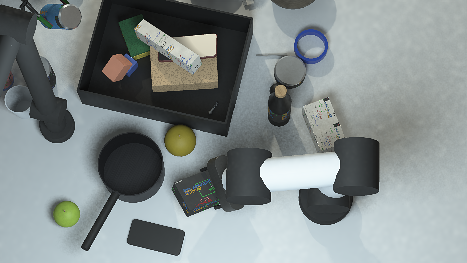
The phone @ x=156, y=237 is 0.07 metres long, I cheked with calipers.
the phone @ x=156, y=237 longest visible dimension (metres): 0.07
